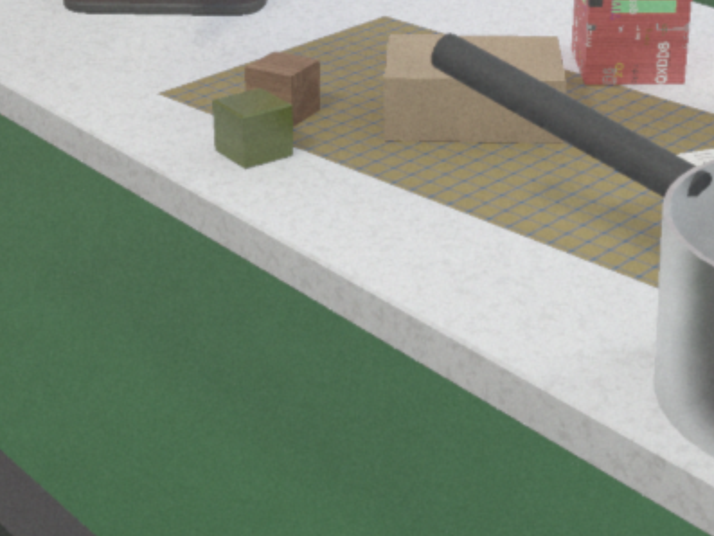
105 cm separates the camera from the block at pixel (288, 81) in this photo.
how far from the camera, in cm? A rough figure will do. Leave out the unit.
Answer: 105
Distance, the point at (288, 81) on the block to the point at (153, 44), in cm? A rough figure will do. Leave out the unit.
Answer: 21
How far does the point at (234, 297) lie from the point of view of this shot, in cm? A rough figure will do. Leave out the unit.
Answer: 231
